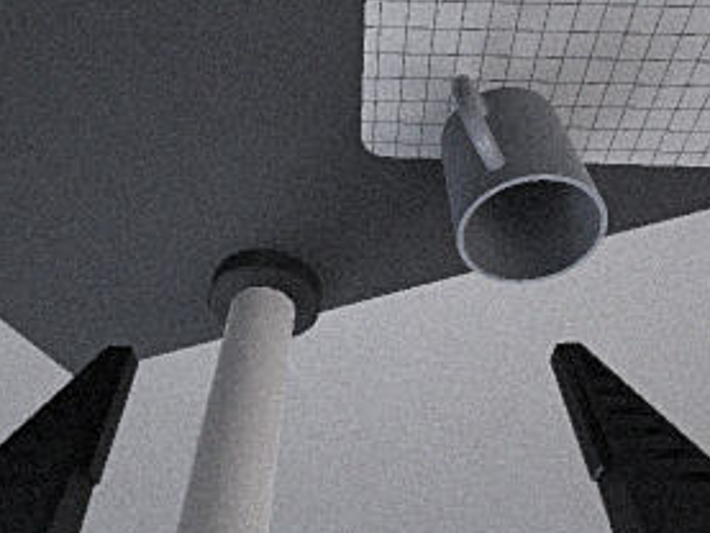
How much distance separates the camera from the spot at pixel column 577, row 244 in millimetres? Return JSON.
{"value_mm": 297}

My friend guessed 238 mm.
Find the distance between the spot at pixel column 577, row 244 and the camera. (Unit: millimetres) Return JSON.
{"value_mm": 297}

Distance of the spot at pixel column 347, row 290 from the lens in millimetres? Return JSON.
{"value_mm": 450}

